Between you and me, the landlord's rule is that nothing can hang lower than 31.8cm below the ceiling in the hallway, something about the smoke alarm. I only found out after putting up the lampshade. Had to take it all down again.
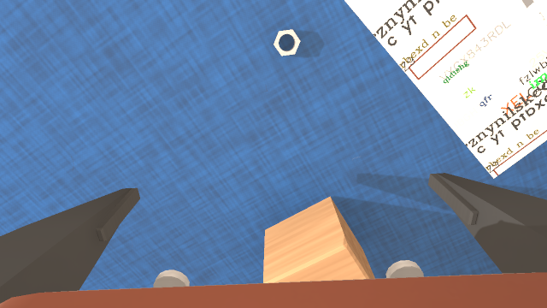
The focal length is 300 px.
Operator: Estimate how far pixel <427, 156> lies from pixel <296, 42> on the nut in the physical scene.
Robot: approximately 8.5cm
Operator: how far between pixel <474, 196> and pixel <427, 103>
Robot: approximately 6.7cm
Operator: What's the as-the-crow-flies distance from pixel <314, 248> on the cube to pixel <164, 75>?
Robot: approximately 9.9cm
